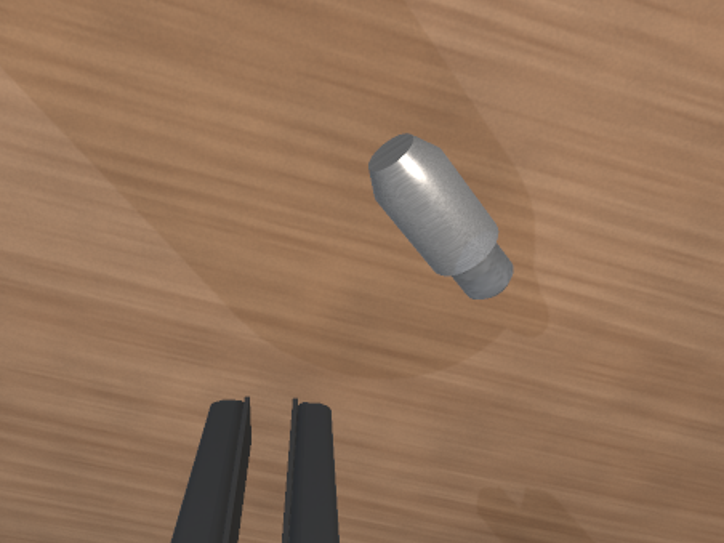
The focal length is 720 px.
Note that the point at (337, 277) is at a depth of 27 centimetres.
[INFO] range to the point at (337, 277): 27 centimetres
